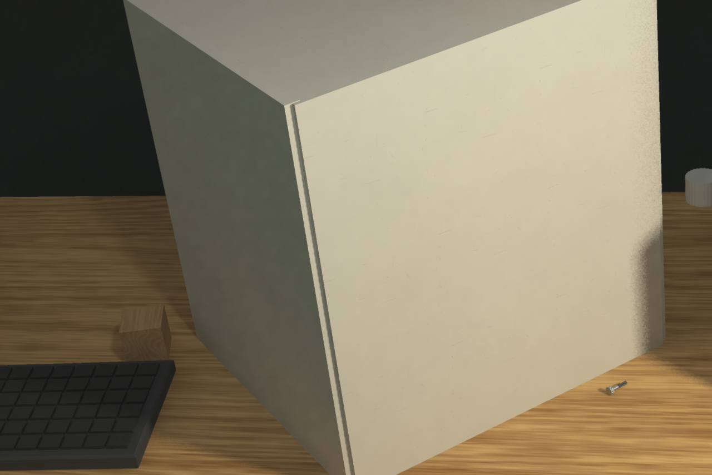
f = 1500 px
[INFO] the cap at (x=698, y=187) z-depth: 1407mm
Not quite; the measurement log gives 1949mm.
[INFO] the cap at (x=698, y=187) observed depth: 1949mm
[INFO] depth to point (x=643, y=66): 1530mm
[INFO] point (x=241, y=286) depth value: 1623mm
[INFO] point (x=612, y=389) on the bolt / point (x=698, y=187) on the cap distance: 420mm
